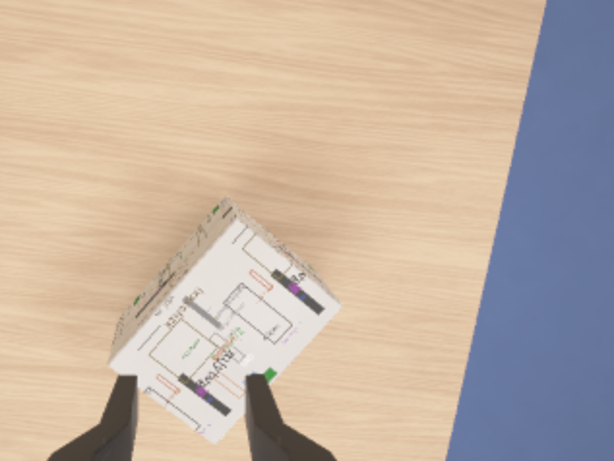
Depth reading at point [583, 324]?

62.1 in.

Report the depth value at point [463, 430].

62.1 in.

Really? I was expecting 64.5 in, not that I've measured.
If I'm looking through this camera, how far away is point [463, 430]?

62.1 in.

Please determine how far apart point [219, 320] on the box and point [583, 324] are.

60 in.

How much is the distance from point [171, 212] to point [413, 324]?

6.6 in.

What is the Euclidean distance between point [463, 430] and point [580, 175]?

29.2 in.

